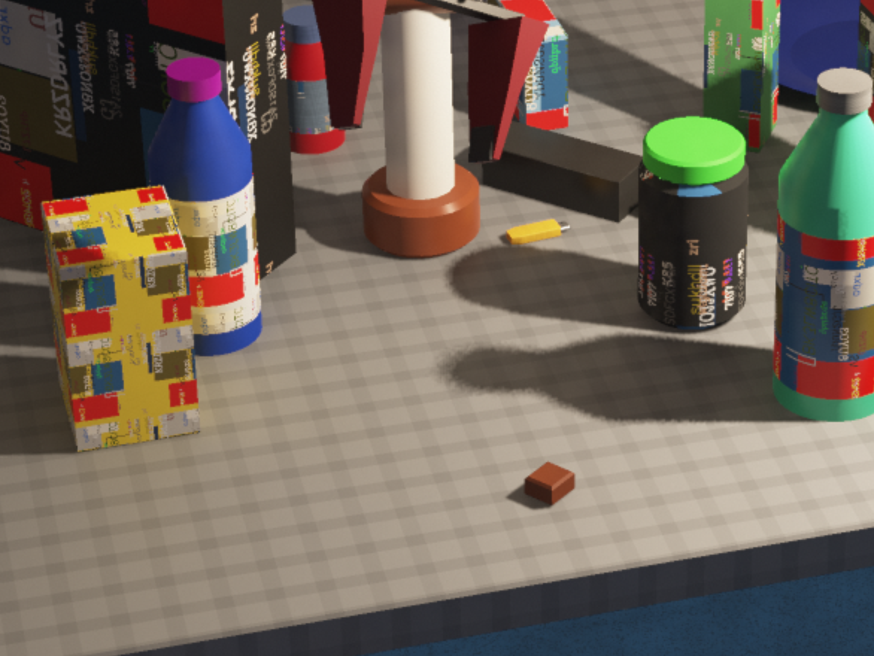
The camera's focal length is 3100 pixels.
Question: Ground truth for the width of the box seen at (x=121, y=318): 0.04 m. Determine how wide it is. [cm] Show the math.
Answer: True size = 4.0 cm (your figure)
So the width is 4.0 cm.
